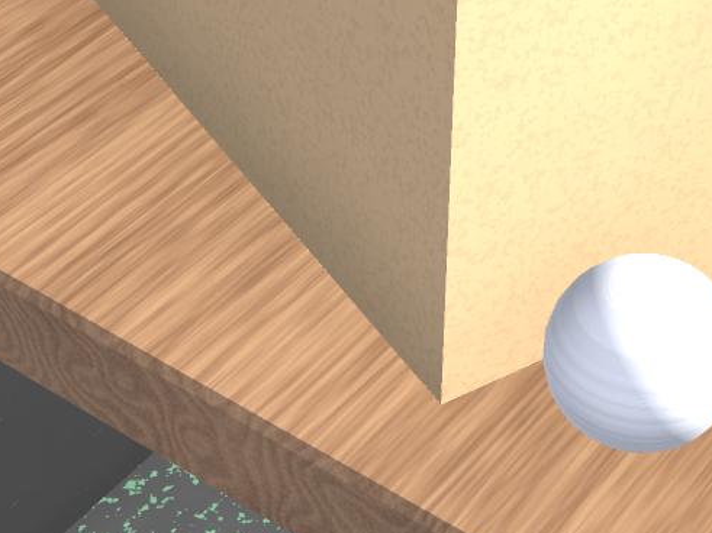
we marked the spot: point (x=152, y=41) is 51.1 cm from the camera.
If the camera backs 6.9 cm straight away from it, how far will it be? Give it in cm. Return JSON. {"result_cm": 58}
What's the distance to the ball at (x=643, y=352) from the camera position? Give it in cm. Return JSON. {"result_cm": 38.1}
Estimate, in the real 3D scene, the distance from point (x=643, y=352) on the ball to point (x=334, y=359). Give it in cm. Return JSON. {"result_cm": 8.5}
